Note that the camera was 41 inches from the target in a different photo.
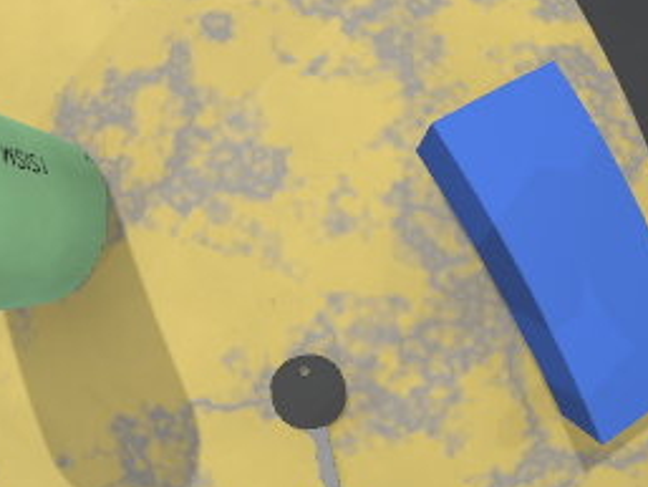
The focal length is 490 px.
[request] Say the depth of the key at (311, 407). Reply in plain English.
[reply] 6.5 inches.
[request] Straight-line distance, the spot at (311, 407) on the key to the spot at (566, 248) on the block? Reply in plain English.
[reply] The distance is about 4 inches.
